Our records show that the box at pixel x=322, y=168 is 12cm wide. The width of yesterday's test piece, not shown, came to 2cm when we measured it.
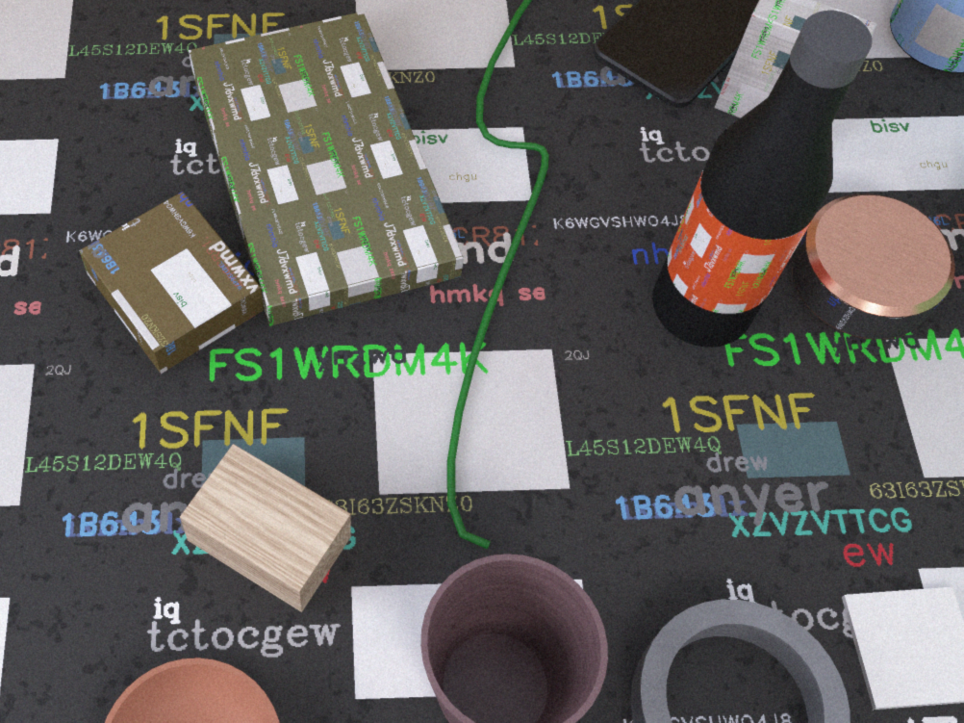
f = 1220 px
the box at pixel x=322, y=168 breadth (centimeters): 12
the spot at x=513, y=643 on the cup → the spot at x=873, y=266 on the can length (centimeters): 30.1
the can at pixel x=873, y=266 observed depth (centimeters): 70.1
